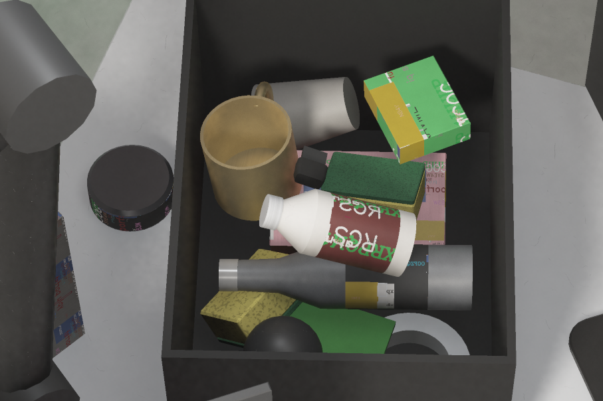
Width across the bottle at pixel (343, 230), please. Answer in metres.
My estimate is 0.06 meters.
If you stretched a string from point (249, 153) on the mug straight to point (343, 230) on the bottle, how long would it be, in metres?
My estimate is 0.21 meters.
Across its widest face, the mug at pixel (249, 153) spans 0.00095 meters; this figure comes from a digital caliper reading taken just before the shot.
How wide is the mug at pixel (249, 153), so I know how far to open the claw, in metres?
0.00095 meters can't be right. It looks like about 0.08 meters.
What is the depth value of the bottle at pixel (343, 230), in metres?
Roughly 2.08 meters from the viewpoint.
